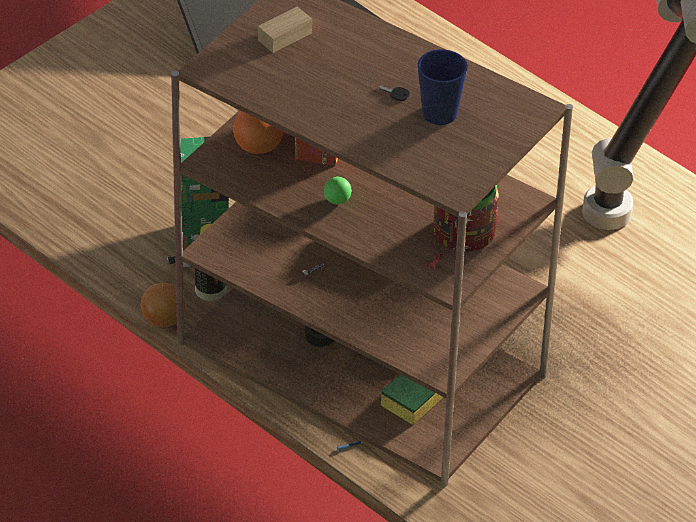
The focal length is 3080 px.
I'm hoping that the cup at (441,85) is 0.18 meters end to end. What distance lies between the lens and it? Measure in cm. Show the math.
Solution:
Physical size ≈ 10.4 cm
Edges: (442, 49), (442, 124)
Apparent size = 124 - 49 = 75 px
Depth = focal length × physical size / apparent size = 3080 × 10.4 / 75 = 427.1 cm
